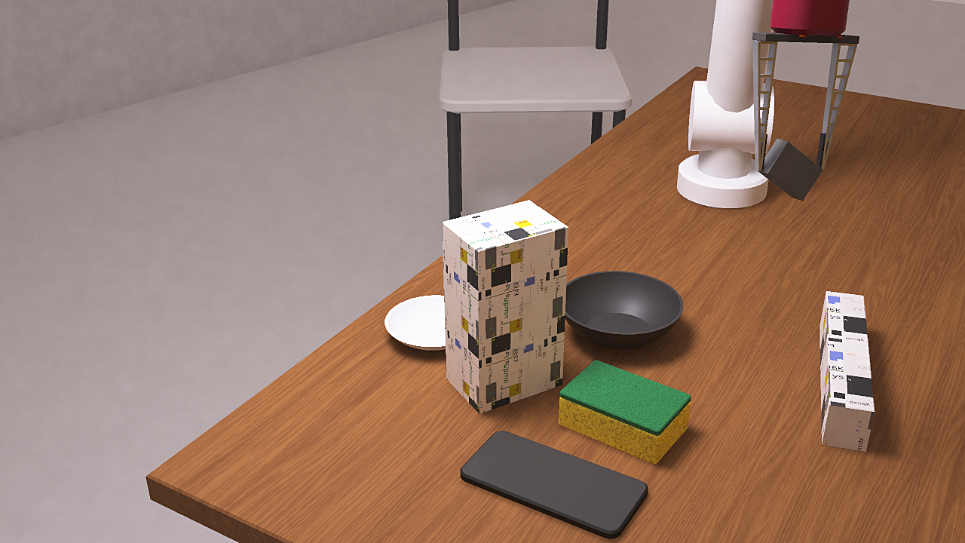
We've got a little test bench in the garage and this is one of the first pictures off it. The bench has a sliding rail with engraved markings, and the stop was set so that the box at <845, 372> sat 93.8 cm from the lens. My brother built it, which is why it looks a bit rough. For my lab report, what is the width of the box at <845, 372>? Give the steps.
Distance ≈ 93.8 cm (as stated)
Edges: (820, 371), (870, 370)
Apparent size = sqrt((870 - 820)^2 + (371 - 370)^2) = 50 px
Focal length ≈ 1020 px
True size = distance * apparent size / focal length = 93.8 * 50 / 1020 = 4.6 cm
